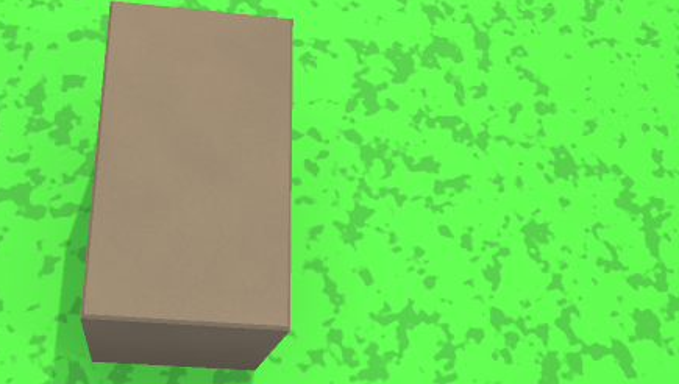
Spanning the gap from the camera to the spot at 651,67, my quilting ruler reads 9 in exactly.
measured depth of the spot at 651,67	9 in
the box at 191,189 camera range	5 in
